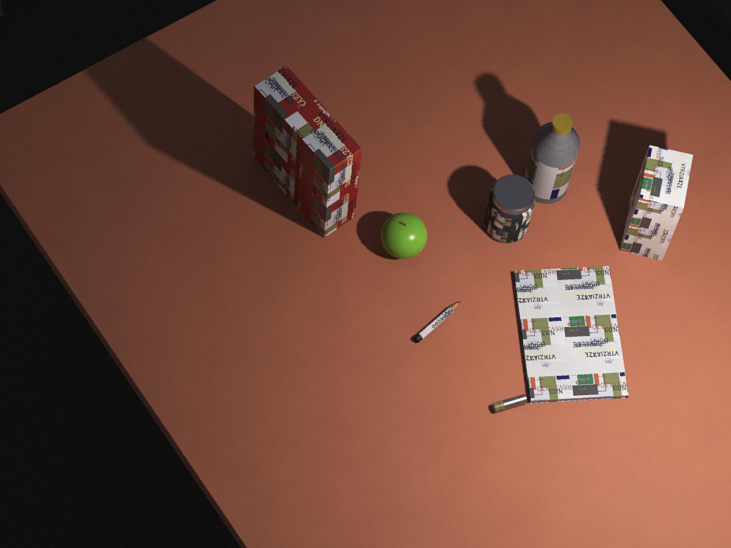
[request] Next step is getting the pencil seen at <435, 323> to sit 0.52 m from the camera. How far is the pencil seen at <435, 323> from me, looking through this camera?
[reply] 3.03 m
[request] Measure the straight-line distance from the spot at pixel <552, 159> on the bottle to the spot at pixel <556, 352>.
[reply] 0.29 m
